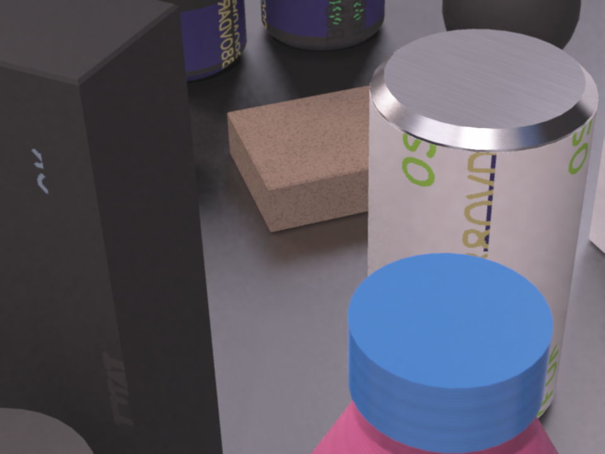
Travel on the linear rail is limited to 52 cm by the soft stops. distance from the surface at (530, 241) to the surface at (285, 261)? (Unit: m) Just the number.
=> 0.15
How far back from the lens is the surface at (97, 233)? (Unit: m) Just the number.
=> 0.258
